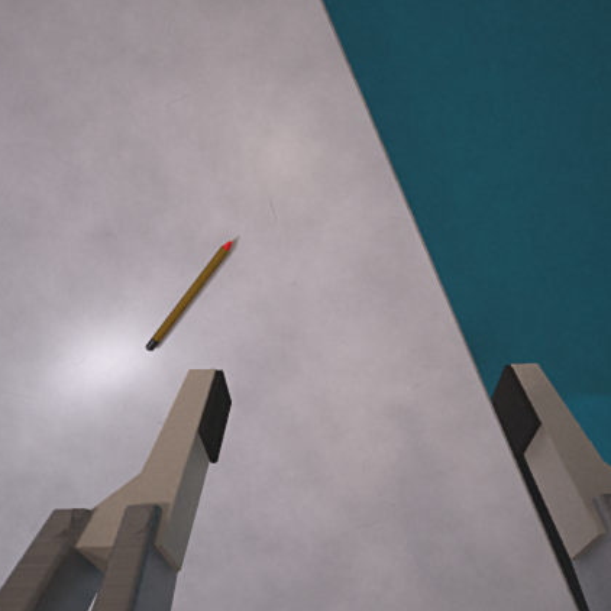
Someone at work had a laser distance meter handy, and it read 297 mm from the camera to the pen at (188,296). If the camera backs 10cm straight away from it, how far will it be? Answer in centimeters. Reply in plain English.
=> That would be 39.7cm.
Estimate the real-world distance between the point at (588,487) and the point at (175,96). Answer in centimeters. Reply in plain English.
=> I get 32.4cm.
